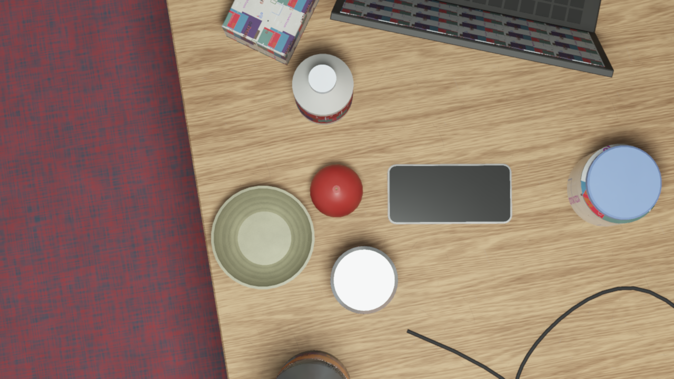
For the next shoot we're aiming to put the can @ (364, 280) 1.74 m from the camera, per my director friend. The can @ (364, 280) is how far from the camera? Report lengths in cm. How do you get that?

True size ≈ 7.3 cm
Edge pixels: (340, 256), (387, 303)
Size in pixels = √((387 - 340)² + (303 - 256)²) = 66 px
Focal length ≈ 1270 px
Distance = focal length × true size / size in pixels = 1270 × 7.3 / 66 = 140.5 cm
